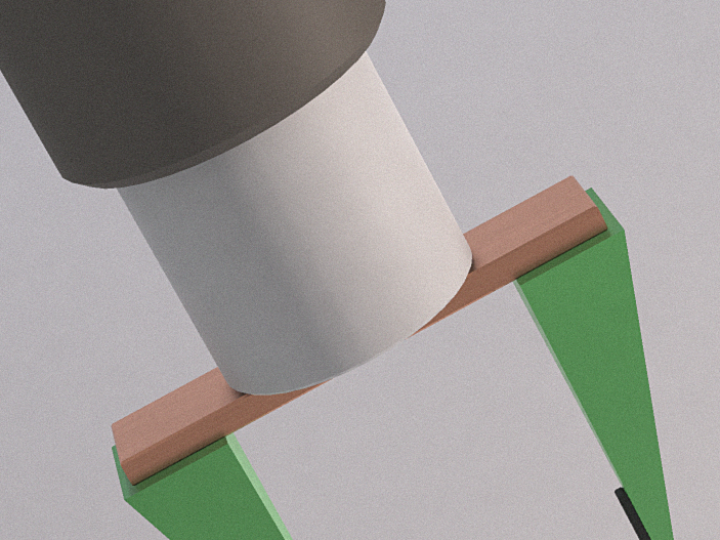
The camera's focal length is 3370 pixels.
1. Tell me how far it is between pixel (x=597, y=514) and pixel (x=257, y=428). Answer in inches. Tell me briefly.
As the crow flies, pixel (x=597, y=514) to pixel (x=257, y=428) is 4.8in.
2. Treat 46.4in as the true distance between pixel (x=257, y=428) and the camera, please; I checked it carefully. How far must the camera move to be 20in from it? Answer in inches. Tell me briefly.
It works out to 26.4in.
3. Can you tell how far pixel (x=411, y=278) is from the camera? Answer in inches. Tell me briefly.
The distance from the camera to pixel (x=411, y=278) is 26.2in.
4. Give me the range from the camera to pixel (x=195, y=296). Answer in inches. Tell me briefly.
The camera is separated from pixel (x=195, y=296) by 26.4in.
